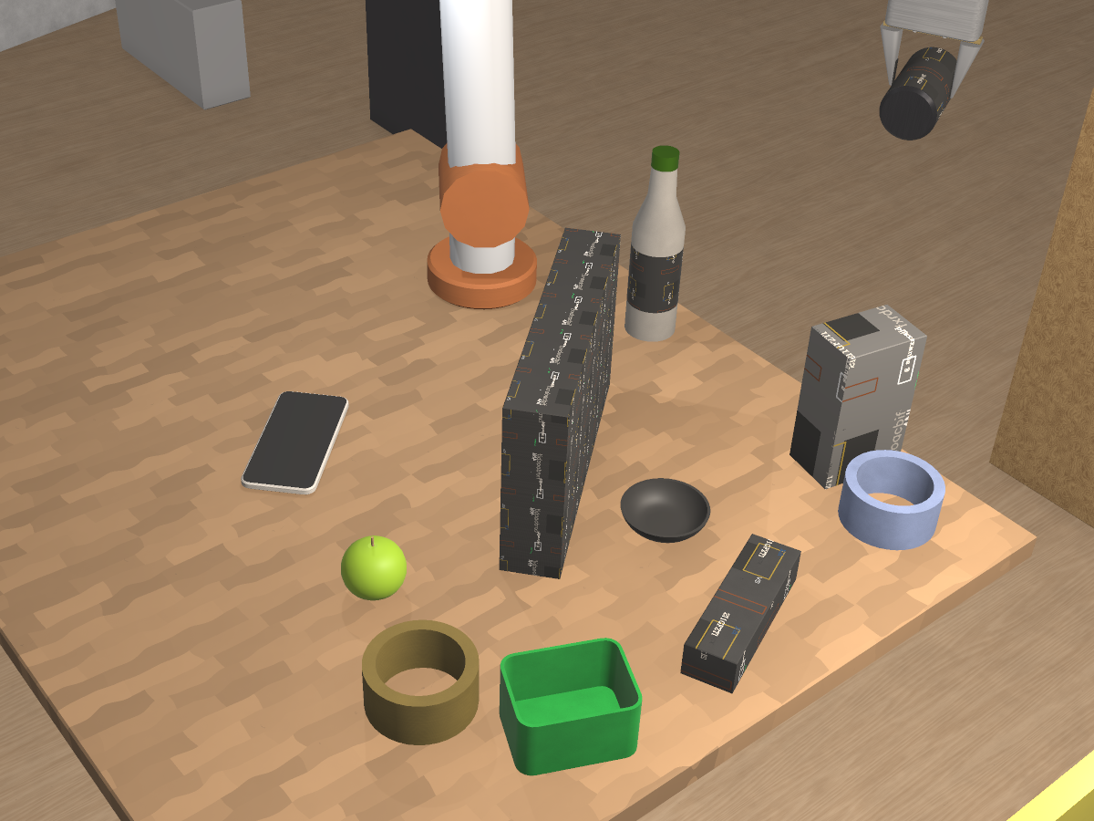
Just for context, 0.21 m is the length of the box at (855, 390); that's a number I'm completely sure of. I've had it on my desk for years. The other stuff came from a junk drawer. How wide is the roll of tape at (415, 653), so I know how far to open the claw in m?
The roll of tape at (415, 653) has a width of 0.11 m.
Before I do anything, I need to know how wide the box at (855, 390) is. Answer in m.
Width-wise, the box at (855, 390) comes in at 0.13 m.
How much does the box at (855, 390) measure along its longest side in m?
The longest visible dimension of the box at (855, 390) is 0.21 m.
